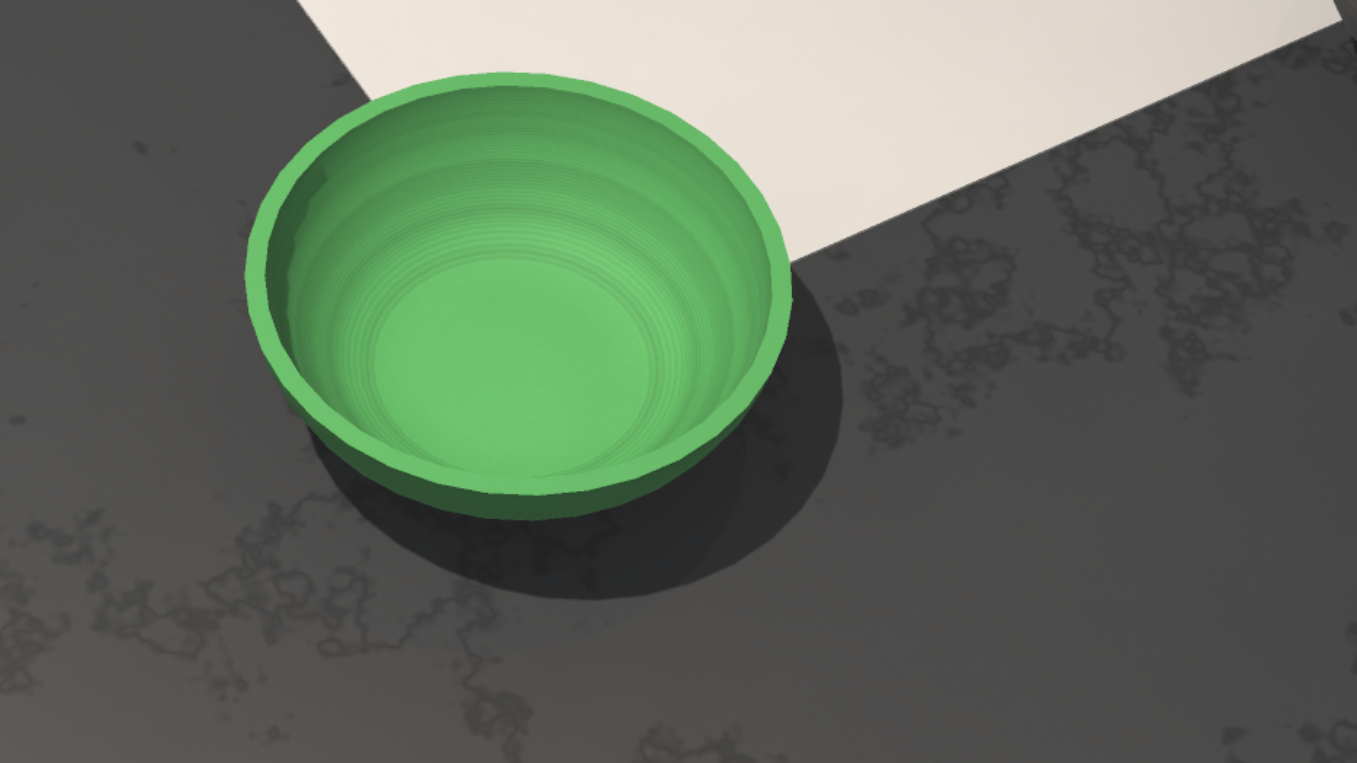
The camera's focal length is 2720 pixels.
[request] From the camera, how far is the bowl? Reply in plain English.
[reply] It's about 17.1 inches away.
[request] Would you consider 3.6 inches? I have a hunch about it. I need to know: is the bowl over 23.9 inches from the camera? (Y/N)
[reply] N.
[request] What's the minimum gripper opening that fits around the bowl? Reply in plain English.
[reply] Somewhere near 3.2 inches.
